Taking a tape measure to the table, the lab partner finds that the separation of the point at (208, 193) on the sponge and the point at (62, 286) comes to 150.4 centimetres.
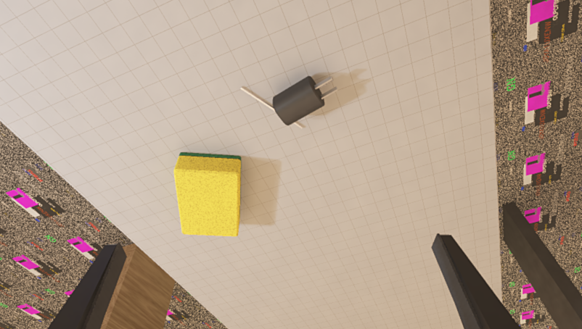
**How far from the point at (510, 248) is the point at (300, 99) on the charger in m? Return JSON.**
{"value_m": 1.354}

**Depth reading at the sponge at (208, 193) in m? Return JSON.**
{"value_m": 0.369}

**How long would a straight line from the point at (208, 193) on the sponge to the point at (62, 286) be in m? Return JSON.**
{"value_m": 1.504}

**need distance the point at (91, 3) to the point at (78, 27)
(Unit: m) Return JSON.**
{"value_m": 0.025}

